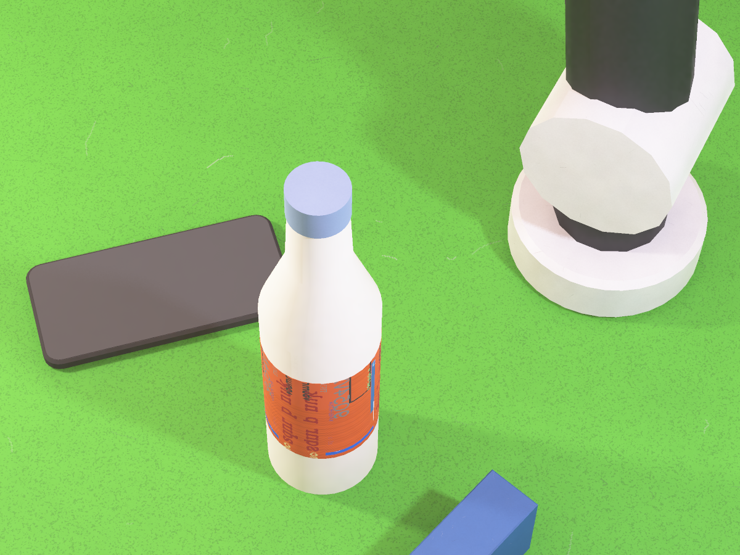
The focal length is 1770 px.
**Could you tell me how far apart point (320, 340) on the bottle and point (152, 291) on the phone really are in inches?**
8.3

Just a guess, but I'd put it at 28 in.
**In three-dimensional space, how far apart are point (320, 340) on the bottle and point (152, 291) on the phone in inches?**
8.3

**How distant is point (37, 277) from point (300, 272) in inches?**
10.4

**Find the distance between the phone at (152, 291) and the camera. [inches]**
39.8

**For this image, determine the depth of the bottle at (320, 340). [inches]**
32.6

